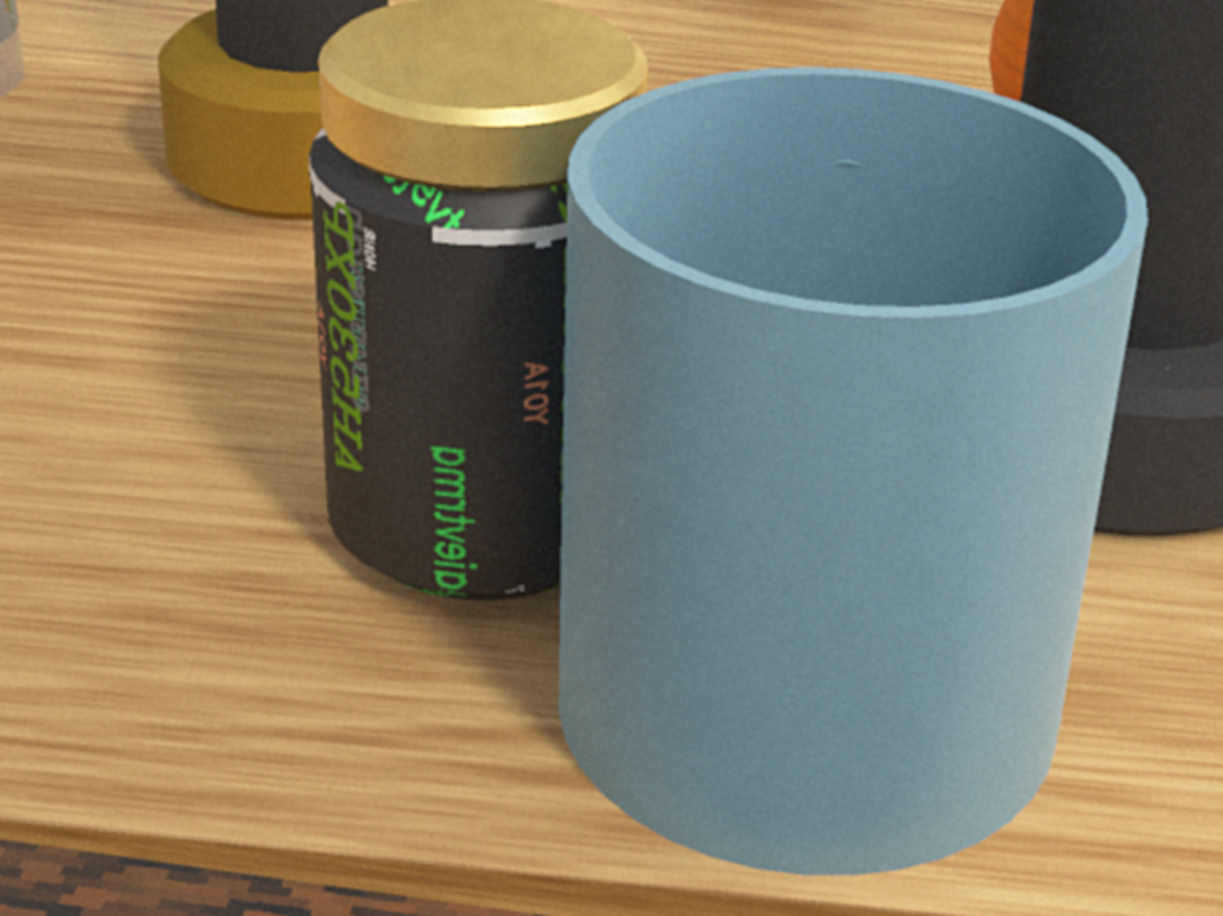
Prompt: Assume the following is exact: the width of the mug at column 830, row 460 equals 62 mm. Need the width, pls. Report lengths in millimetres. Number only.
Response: 62

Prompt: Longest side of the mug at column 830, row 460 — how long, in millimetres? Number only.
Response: 99

